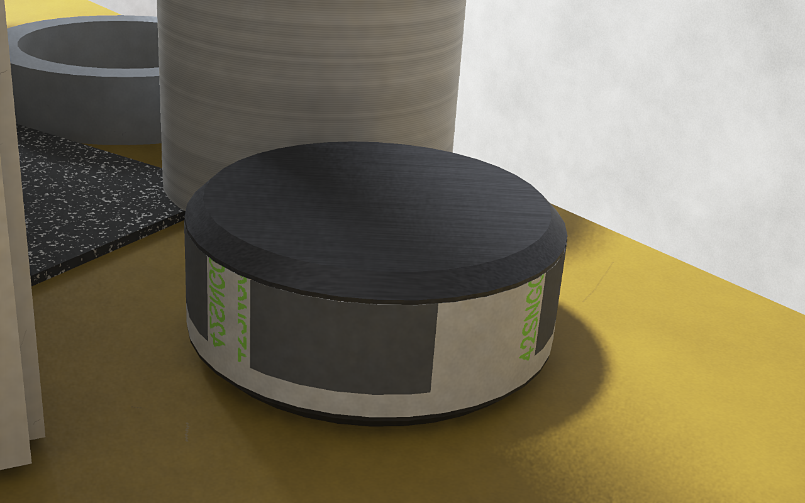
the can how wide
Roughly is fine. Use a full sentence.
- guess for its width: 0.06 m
Measured across, the can comes to 0.08 m.
